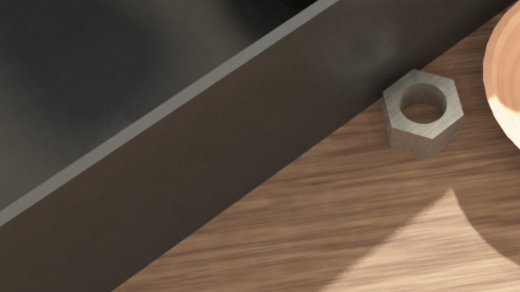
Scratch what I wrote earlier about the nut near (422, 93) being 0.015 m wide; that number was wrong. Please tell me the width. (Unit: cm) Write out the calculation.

Distance from the camera ~ 43.5 cm
Edge pixels: (382, 102), (461, 124)
Apparent size = sqrt((461 - 382)**2 + (124 - 102)**2) = 82 px
Focal length ~ 1250 px
Actual size = distance from the camera * apparent size / focal length = 43.5 * 82 / 1250 = 2.9 cm
